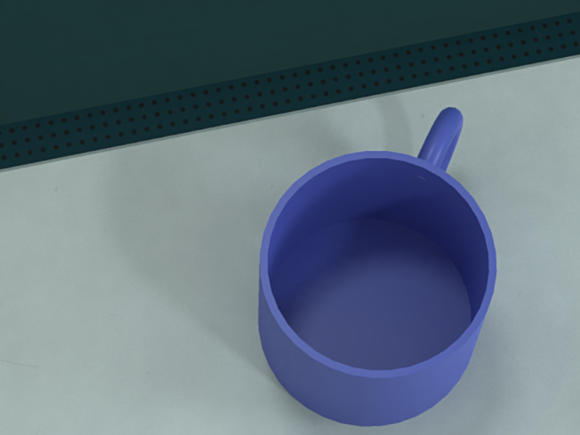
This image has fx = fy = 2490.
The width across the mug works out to 9.4 centimeters.
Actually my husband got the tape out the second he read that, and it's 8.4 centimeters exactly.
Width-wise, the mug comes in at 8.4 centimeters.
